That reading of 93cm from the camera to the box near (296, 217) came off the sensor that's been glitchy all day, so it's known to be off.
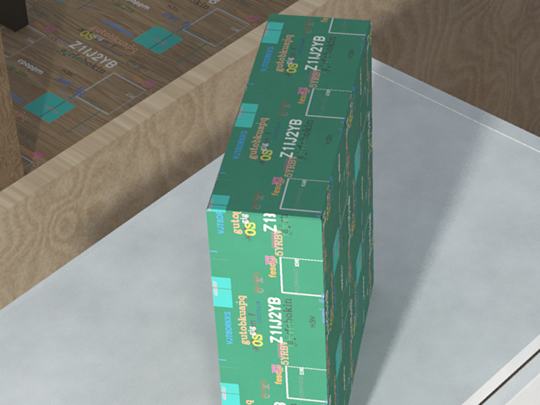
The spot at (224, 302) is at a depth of 93.3cm.
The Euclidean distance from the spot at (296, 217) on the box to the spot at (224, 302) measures 7.1cm.
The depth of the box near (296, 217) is 88.8cm.
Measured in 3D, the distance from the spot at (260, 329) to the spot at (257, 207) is 7.7cm.
